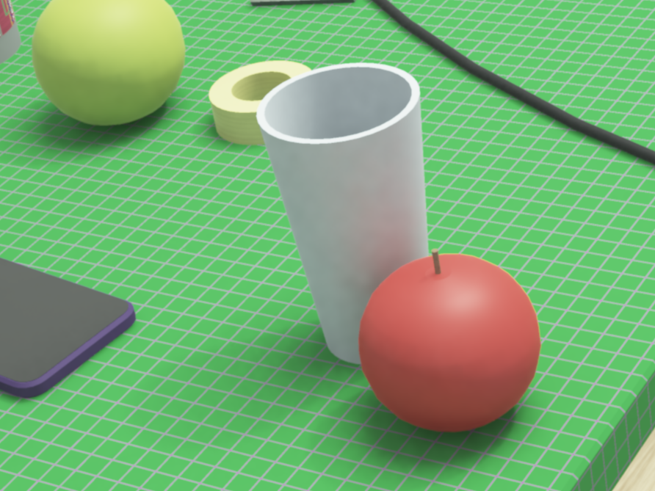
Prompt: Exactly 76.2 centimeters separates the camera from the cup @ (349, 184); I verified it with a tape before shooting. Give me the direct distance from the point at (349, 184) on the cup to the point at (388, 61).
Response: 30.1 centimeters

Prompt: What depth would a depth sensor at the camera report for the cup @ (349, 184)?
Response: 76.2 centimeters

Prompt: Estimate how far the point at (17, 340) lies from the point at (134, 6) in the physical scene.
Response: 21.8 centimeters

